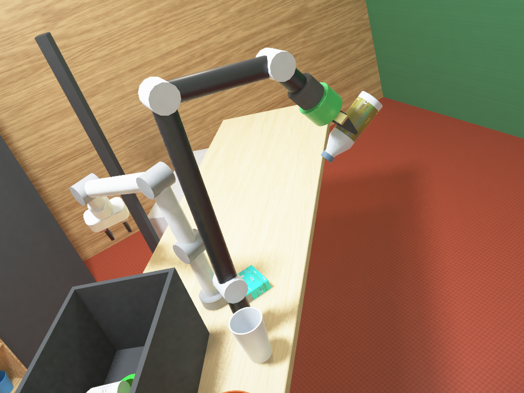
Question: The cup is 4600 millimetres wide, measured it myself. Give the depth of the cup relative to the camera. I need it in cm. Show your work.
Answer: 4600 millimetres can't be right, so I'll go by the picture.
Real span: about 6.5 cm
Edge pixels: (239, 344), (265, 326)
Span in the image = sqrt((265 - 239)^2 + (344 - 326)^2) = 32 px
Focal length: about 500 px
Depth = focal length * real span / span in the image = 500 * 6.5 / 32 = 101.6 cm
